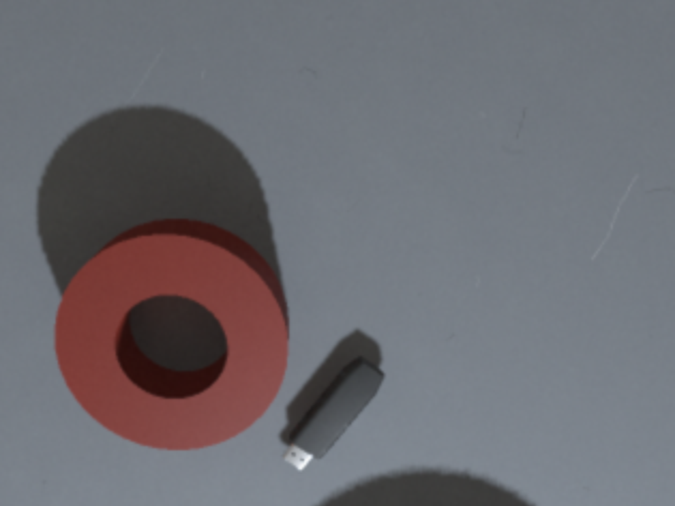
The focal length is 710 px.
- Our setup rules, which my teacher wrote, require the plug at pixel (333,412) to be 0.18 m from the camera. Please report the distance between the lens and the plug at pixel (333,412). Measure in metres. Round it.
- 0.22 m.
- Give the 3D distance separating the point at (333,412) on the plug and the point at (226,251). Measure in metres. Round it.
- 0.06 m.
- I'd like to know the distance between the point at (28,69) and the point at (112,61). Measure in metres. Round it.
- 0.02 m.
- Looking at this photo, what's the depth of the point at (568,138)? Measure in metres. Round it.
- 0.21 m.
